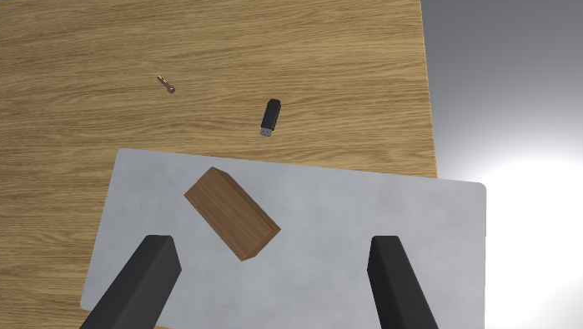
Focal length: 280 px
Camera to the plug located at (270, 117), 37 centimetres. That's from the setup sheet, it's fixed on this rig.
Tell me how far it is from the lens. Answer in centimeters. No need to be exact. 37
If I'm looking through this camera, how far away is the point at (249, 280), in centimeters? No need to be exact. 34
